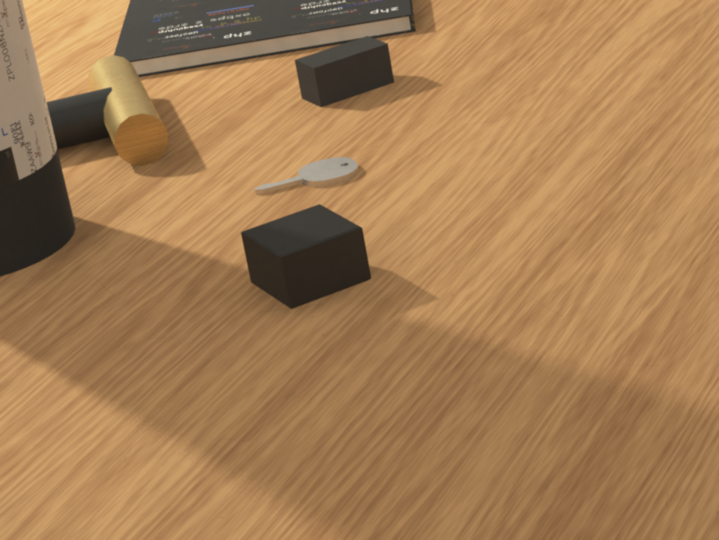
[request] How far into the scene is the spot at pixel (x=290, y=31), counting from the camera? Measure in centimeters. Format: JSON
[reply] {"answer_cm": 120}
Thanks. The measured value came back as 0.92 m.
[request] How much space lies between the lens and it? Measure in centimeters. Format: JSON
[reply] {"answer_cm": 92}
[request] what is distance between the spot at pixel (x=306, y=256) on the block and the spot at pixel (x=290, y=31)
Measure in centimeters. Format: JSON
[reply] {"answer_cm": 26.9}
